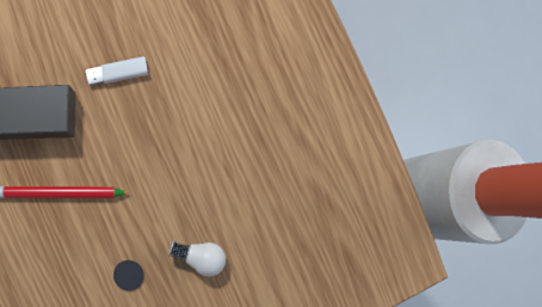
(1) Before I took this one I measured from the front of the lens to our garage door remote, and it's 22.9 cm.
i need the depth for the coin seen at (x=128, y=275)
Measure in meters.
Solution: around 0.374 meters
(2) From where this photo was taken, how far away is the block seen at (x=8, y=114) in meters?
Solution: around 0.347 meters
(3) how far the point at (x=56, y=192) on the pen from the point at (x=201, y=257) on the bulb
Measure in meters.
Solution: around 0.12 meters
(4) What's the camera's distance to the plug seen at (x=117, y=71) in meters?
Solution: around 0.384 meters
